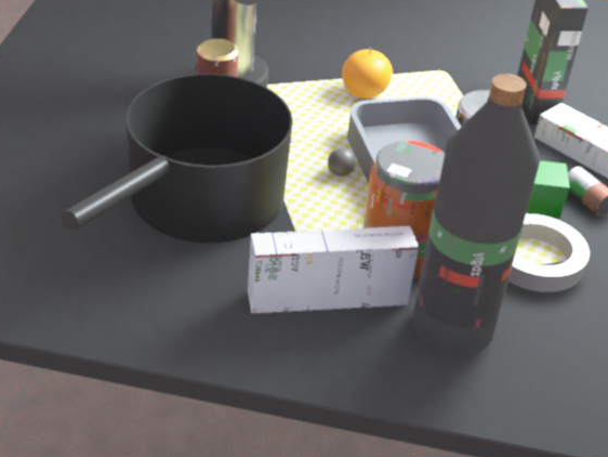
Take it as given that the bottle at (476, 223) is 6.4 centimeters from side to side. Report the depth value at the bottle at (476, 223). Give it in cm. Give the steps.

Physical size = 6.4 cm, as given
Edges: (435, 202), (522, 225)
Size in the image = sqrt((522 - 435)^2 + (225 - 202)^2) = 90 px
Focal length ≈ 1060 px
Depth = focal length * physical size / size in the image = 1060 * 6.4 / 90 = 75.4 cm
